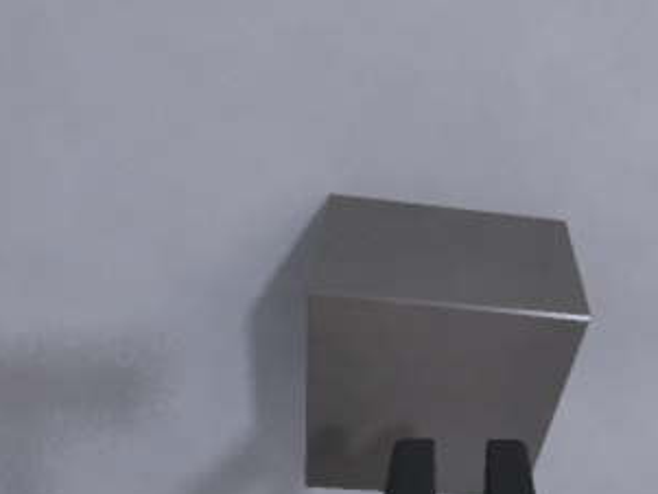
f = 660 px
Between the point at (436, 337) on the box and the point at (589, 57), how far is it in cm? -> 8.2 centimeters
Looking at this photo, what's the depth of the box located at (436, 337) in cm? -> 16.6 centimeters
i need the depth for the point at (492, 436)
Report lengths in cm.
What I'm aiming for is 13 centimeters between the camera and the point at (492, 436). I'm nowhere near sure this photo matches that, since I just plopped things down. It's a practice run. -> 18.7 centimeters
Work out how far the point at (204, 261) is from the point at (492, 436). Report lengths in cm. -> 10.4 centimeters
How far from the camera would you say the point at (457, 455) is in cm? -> 19.4 centimeters
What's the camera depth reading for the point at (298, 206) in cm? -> 20.2 centimeters
